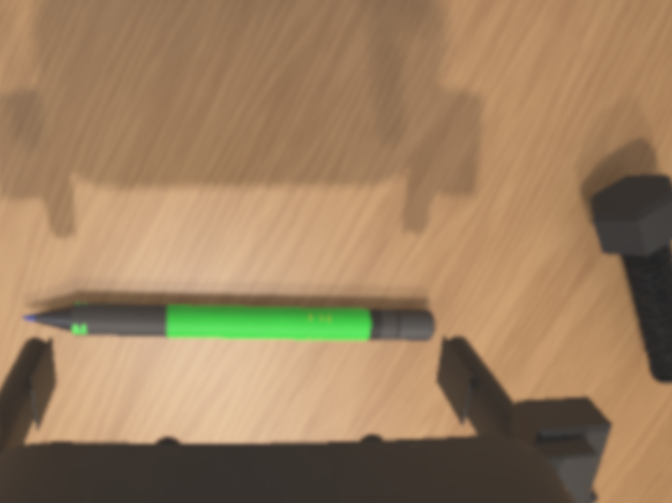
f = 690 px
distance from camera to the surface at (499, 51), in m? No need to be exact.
Roughly 0.22 m
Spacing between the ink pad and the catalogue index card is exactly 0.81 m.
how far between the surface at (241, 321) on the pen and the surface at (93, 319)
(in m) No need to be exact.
Roughly 0.05 m
